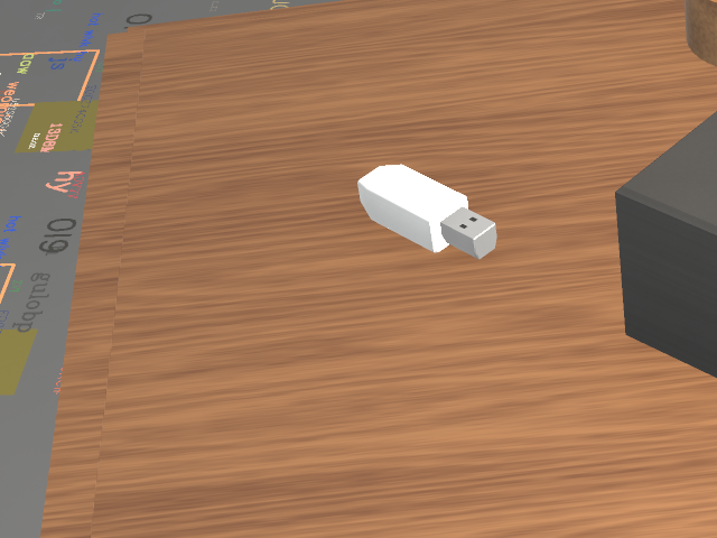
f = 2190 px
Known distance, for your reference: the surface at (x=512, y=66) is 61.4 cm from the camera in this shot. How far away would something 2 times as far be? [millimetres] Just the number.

1228

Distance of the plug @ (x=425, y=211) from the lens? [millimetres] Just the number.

548

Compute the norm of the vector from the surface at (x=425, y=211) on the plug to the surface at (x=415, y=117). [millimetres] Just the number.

59

